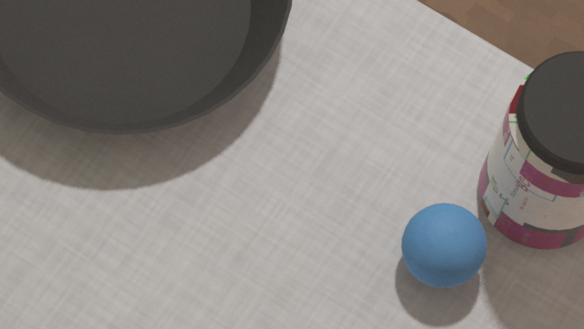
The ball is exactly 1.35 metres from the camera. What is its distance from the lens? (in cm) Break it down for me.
Distance ≈ 135.0 cm (as stated)
Answer: 135.0 cm
